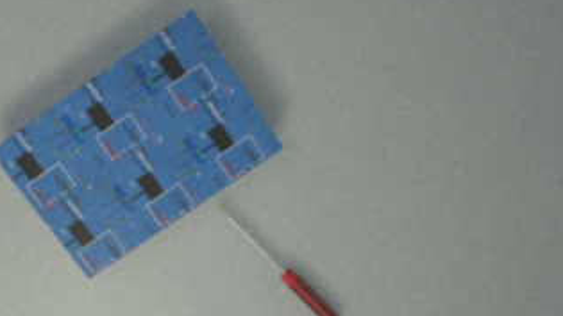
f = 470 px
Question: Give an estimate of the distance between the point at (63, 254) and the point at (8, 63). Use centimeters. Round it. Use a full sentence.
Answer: The Euclidean distance from the point at (63, 254) to the point at (8, 63) measures 16 cm.

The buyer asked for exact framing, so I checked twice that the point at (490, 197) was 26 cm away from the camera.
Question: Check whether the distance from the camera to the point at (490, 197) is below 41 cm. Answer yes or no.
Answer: Yes.

